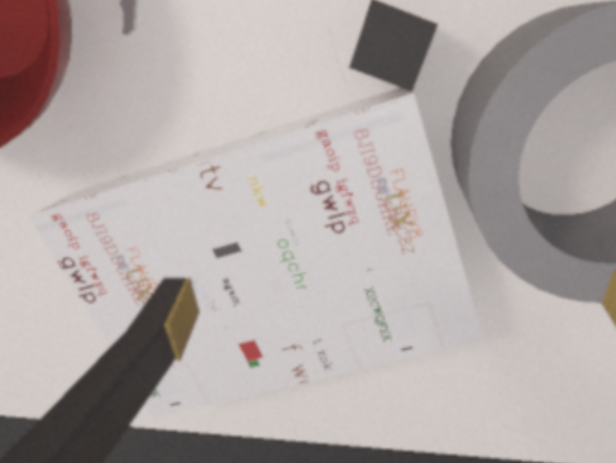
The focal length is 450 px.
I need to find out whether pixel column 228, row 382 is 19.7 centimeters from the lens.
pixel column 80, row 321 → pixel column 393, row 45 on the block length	22.4 centimeters
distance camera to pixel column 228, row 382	23.7 centimeters
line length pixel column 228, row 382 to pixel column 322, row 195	11 centimeters
